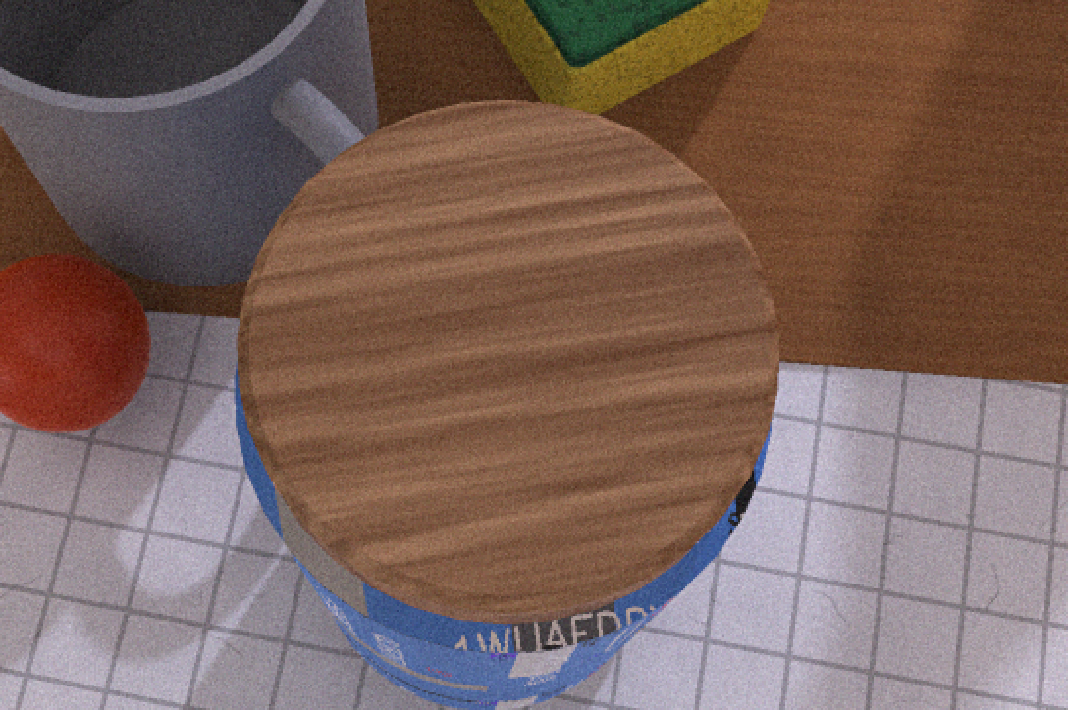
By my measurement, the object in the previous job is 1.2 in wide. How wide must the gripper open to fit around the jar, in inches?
Maybe 3.2 in.
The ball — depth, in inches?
Estimated at 11.6 in.
